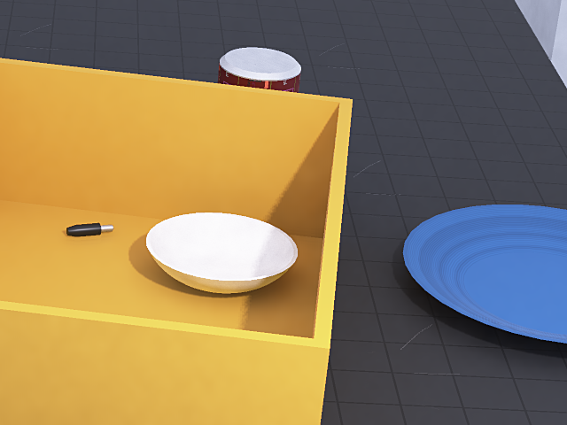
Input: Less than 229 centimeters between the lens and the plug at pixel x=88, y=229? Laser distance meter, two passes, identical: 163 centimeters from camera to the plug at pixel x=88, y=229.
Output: yes
